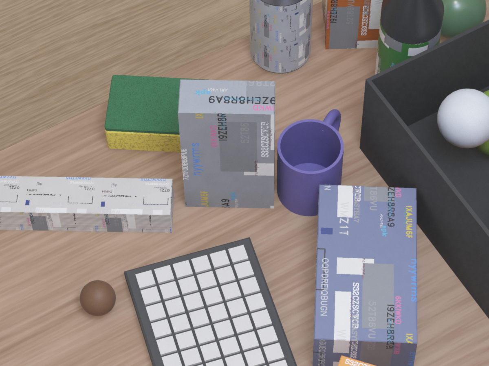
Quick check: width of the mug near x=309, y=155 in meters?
approx. 0.06 metres
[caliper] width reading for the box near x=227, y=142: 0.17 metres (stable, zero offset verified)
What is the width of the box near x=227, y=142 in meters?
0.17 metres
